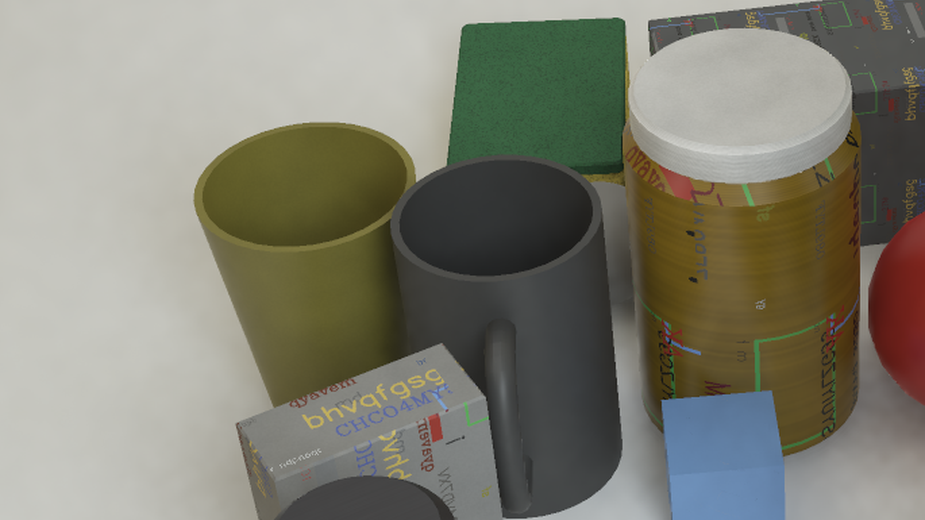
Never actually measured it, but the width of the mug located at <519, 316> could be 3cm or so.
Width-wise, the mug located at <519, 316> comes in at 7cm.
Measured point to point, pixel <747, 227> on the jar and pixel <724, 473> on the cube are 8cm apart.
